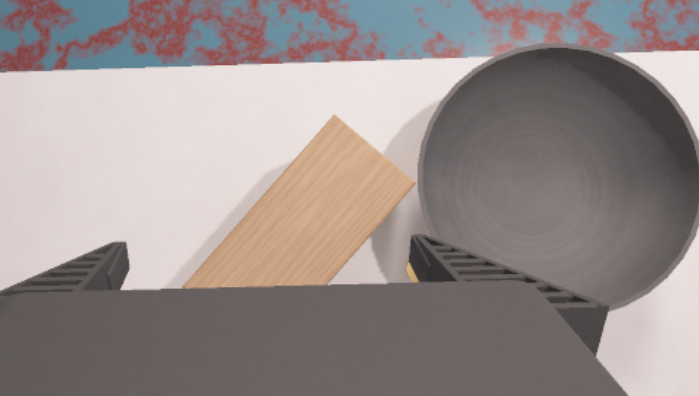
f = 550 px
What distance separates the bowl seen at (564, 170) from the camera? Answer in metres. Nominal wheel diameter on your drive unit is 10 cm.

The bowl seen at (564, 170) sits 0.384 metres from the camera.

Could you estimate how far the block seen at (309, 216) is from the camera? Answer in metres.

The block seen at (309, 216) has a depth from the camera of 0.303 metres.

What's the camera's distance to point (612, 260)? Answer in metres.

The depth of point (612, 260) is 0.363 metres.

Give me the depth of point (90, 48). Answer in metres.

Seen from the camera, point (90, 48) lies at a depth of 0.383 metres.

